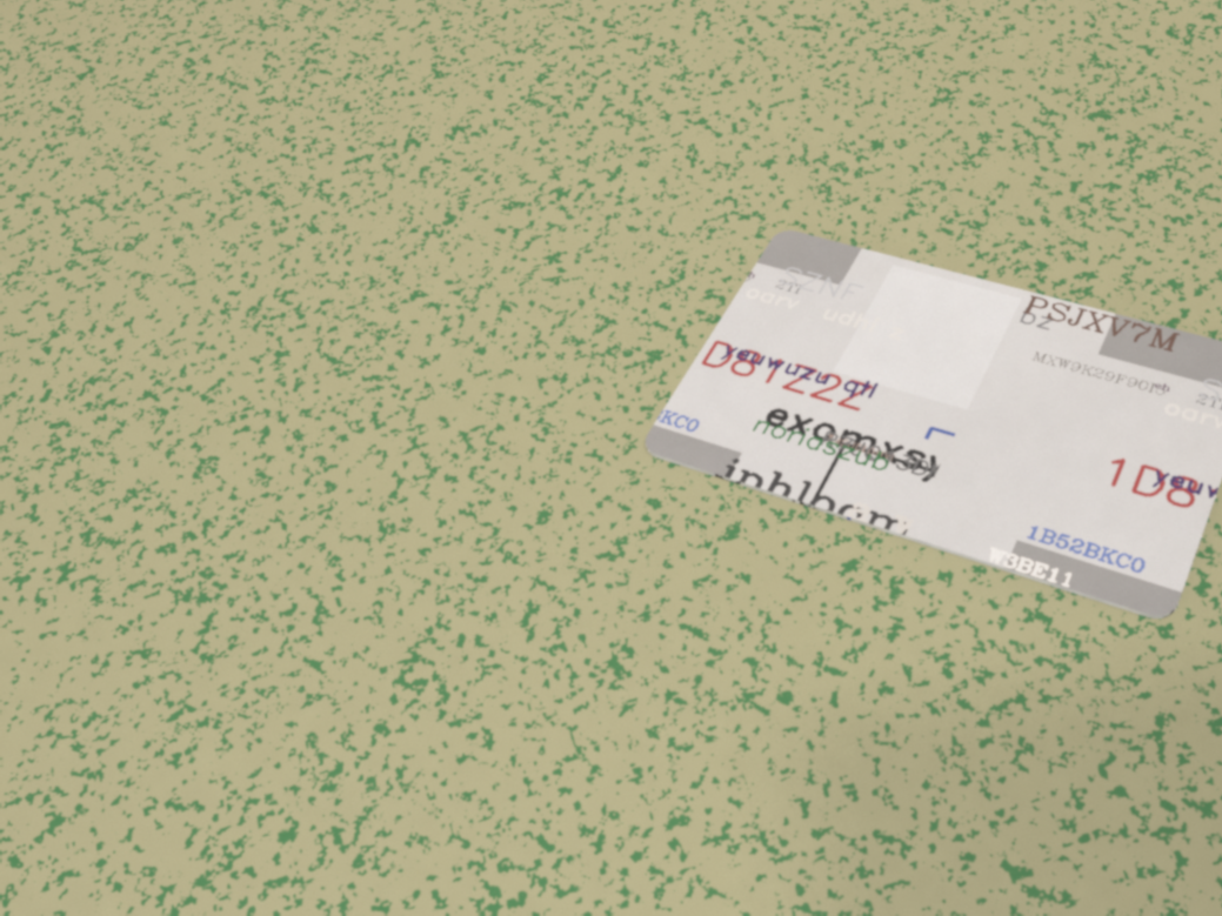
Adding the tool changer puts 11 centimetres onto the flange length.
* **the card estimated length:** 8.6 centimetres
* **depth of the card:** 23.7 centimetres
